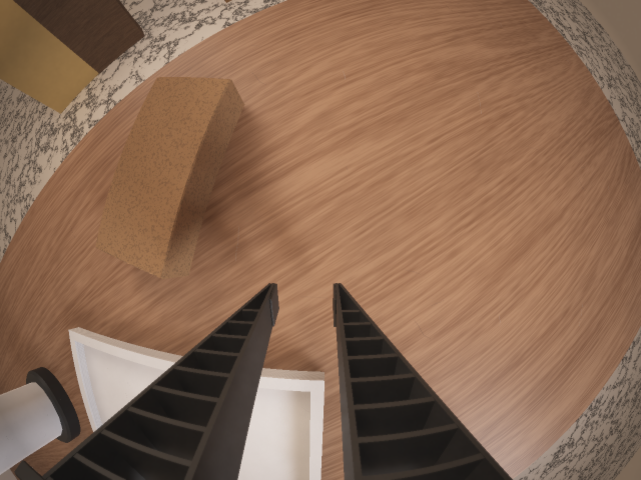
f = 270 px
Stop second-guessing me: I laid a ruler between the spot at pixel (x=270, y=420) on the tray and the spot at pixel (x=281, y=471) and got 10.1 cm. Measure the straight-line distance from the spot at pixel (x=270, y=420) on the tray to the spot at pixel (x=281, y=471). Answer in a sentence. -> The Euclidean distance from the spot at pixel (x=270, y=420) on the tray to the spot at pixel (x=281, y=471) measures 10.1 cm.
